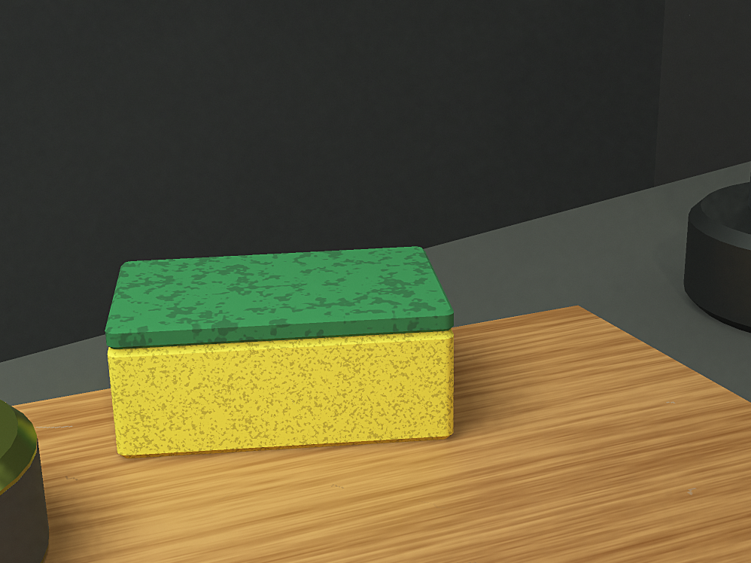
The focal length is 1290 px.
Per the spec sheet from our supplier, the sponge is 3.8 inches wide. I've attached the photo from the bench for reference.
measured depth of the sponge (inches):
14.2
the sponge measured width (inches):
3.8
